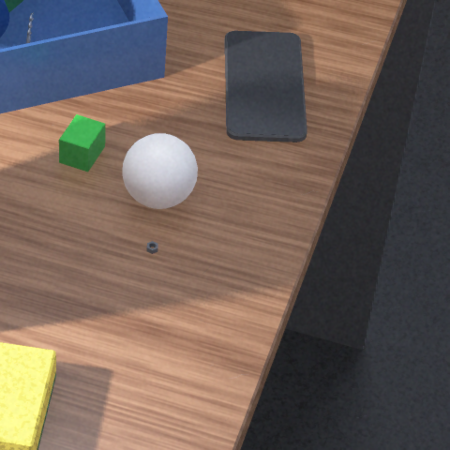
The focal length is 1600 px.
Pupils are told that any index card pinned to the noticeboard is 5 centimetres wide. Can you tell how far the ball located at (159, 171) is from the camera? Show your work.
True size: about 6.5 cm
Opposite edges: (127, 154), (193, 187)
Apparent size = sqrt((193 - 127)^2 + (187 - 154)^2) = 74 px
Depth = focal length * true size / apparent size = 1600 * 6.5 / 74 = 140.5 cm
